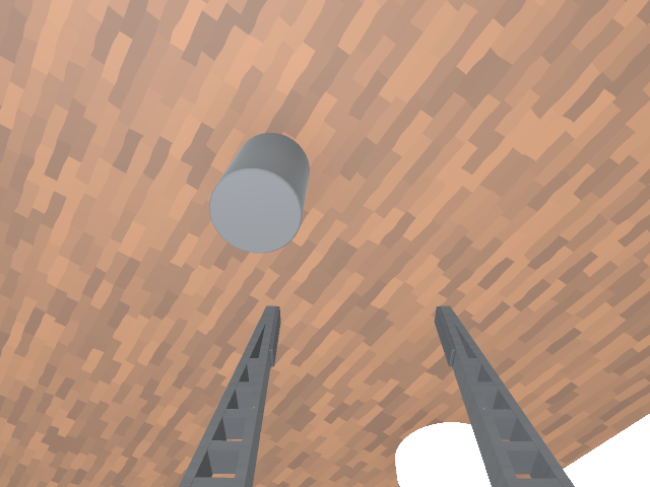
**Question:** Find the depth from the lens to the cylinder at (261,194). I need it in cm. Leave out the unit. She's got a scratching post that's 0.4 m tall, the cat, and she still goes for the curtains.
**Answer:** 20

